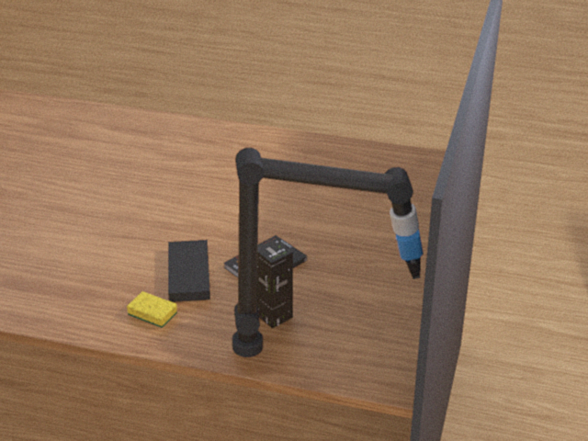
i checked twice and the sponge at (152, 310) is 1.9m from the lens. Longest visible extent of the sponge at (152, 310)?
0.08m.
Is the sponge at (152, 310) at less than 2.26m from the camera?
Yes.
